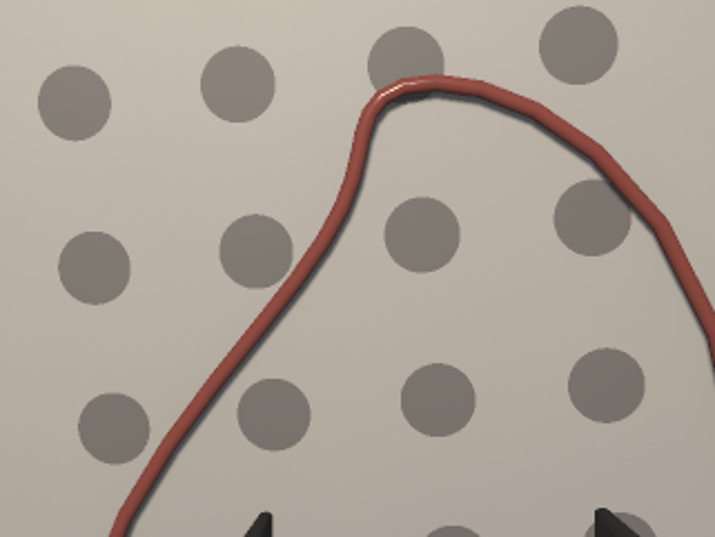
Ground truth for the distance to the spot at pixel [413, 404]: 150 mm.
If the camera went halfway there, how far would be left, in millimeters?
75 mm
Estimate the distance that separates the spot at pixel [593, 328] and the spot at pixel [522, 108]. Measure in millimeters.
49 mm
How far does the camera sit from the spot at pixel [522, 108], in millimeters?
142 mm
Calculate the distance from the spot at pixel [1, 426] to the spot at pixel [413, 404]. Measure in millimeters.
92 mm
